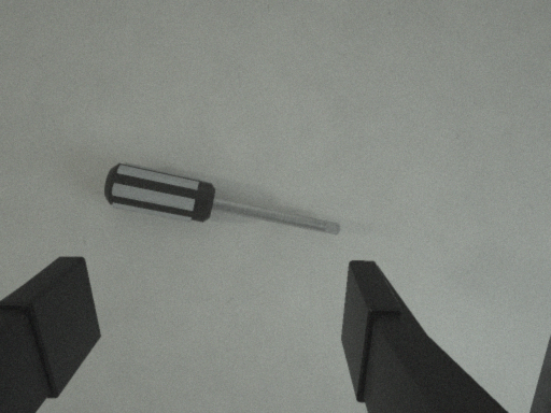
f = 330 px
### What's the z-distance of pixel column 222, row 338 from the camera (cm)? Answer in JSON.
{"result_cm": 19.6}

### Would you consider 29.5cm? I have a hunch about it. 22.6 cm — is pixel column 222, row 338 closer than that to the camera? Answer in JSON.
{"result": true}

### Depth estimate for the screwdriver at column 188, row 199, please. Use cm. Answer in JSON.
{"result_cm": 17.7}

